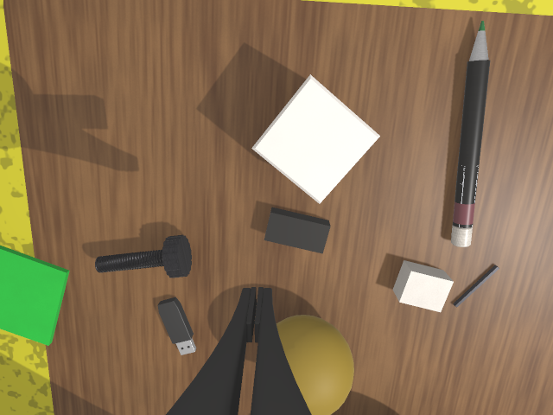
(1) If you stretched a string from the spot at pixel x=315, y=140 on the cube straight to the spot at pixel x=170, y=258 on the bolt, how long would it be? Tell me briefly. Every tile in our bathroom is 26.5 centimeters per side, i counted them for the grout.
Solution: I'd say 12.3 centimeters.
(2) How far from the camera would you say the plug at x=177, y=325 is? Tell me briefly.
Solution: It's 28 centimeters away.
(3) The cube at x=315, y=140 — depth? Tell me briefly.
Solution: Close to 19.7 centimeters.
